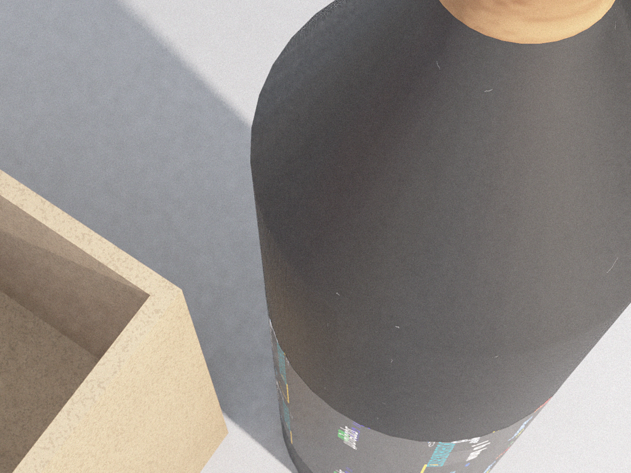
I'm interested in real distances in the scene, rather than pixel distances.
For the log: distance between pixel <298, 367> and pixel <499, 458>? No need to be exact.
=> 11 centimeters
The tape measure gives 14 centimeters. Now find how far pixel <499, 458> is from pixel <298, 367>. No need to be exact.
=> 14 centimeters
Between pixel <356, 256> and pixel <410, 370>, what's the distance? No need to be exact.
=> 4 centimeters
